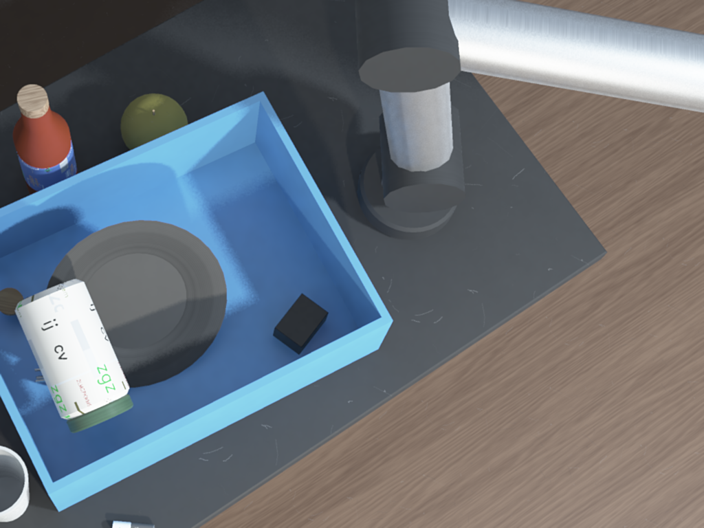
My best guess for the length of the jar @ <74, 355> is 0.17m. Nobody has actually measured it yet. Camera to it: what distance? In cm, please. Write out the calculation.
Real span ≈ 14.4 cm
Opposite edges: (46, 289), (103, 420)
Span in pixels = √((103 - 46)² + (420 - 289)²) = 143 px
Focal length ≈ 1370 px
Distance = focal length · real span / span in pixels = 1370 · 14.4 / 143 = 138.0 cm
